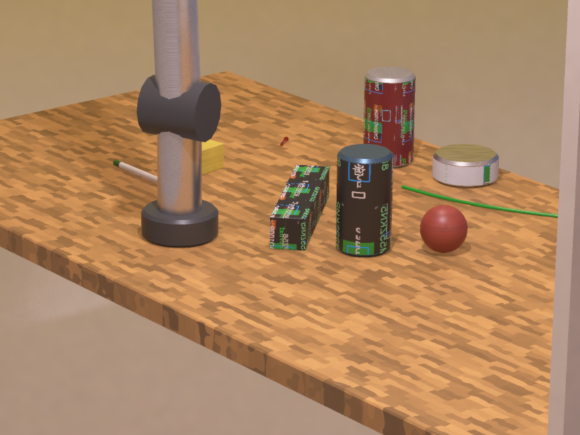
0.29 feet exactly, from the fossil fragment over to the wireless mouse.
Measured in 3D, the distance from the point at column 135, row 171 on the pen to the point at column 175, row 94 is 1 foot.
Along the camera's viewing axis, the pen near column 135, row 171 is 10.5 feet out.
